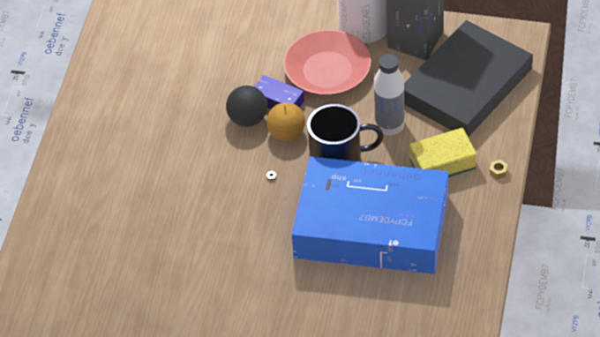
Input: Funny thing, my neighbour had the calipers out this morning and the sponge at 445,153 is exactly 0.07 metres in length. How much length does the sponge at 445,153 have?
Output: 0.07 metres.
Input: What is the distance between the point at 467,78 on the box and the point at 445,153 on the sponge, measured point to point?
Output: 0.12 metres.
